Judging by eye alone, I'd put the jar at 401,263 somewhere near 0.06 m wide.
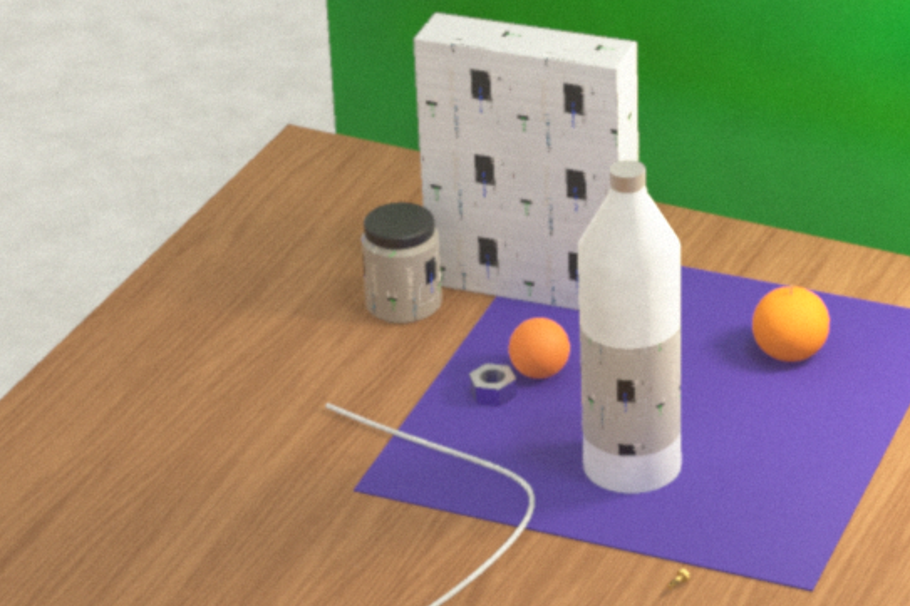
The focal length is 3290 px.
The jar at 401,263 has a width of 0.07 m.
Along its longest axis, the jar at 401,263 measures 0.12 m.
